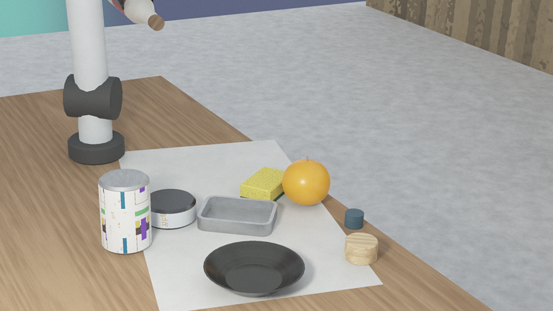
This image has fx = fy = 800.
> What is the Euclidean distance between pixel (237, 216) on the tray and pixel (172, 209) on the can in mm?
The segment joining pixel (237, 216) on the tray and pixel (172, 209) on the can has a length of 114mm.
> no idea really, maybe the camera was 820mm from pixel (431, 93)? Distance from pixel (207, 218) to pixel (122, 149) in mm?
The 3D distance between pixel (122, 149) and pixel (207, 218) comes to 328mm.
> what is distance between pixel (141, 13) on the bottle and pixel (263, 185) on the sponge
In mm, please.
Taking depth into account, pixel (141, 13) on the bottle and pixel (263, 185) on the sponge are 531mm apart.
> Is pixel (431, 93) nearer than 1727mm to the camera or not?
no
